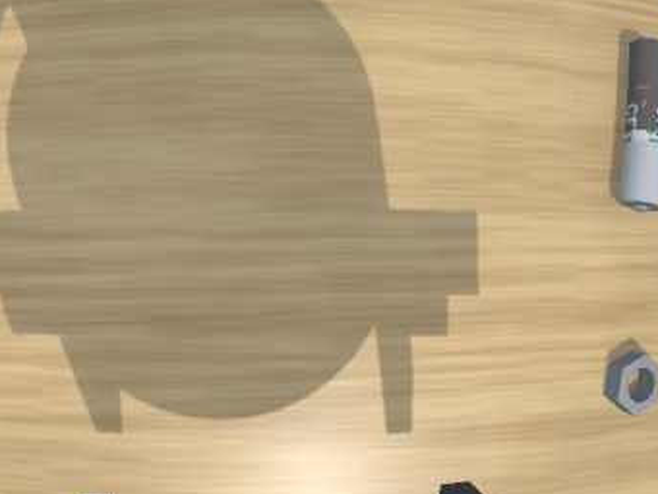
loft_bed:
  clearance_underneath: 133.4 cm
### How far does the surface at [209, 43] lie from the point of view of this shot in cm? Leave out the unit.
15.8

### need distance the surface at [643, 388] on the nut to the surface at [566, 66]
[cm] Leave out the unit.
9.8

